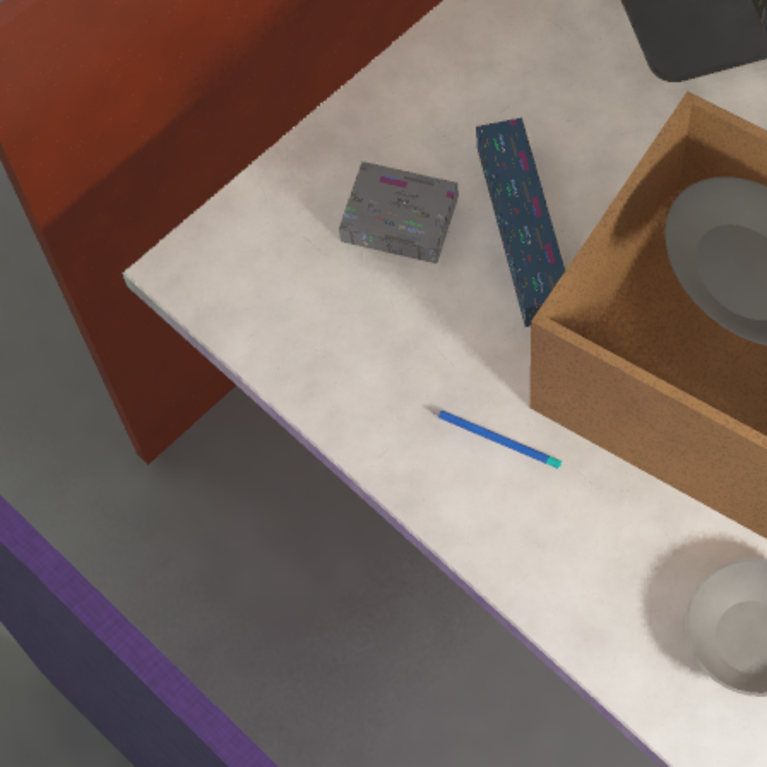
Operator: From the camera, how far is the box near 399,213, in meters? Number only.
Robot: 1.71
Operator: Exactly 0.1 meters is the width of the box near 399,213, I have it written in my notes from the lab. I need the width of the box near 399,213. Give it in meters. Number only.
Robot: 0.1
